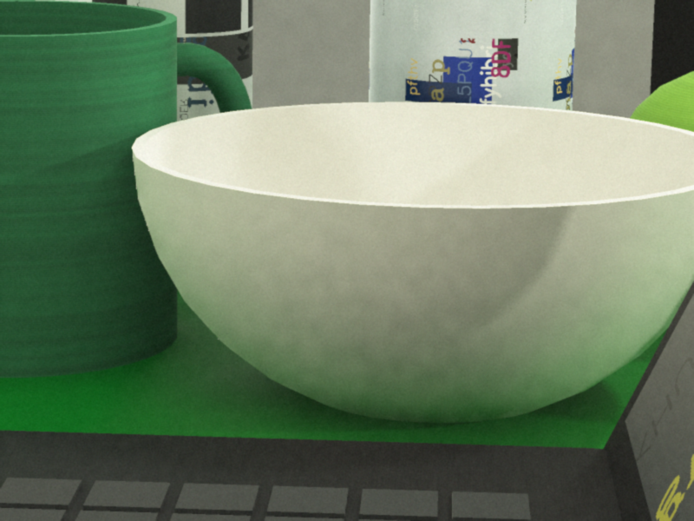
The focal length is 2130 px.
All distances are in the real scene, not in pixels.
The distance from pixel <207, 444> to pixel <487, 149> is 7.3 in.
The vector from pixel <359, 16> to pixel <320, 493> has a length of 123.5 in.
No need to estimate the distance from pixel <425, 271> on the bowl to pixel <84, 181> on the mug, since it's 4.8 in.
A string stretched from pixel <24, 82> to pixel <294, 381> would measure 4.2 in.
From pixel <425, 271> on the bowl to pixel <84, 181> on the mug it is 4.8 in.
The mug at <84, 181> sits 22.4 in from the camera.
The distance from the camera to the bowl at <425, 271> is 19.2 in.
